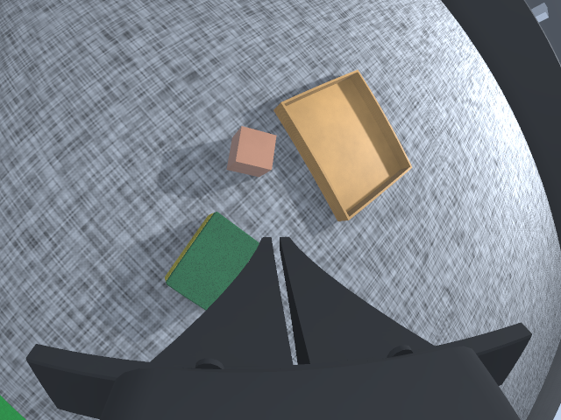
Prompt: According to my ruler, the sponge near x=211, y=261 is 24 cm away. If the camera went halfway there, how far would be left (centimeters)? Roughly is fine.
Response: Going by the figure you gave, it's 12 cm.

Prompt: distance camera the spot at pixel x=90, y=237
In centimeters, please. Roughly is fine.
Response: The depth is 23 cm.

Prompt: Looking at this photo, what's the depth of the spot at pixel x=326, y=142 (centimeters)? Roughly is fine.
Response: 33 cm.

